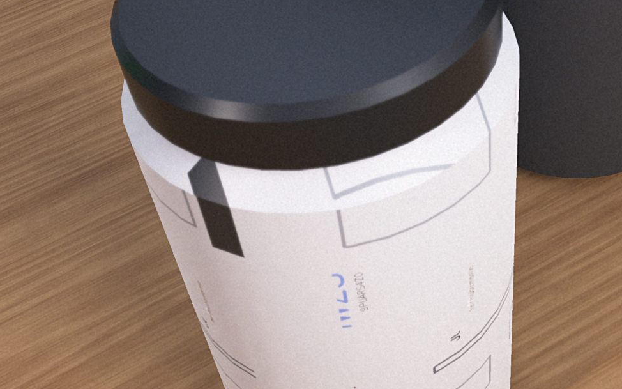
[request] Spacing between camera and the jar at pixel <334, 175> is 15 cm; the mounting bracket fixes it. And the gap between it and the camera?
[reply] 15 cm.
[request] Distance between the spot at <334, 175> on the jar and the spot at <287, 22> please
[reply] 3 cm.
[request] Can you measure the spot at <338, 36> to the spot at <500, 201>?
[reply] 5 cm.
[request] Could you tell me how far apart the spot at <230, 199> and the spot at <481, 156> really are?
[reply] 4 cm.
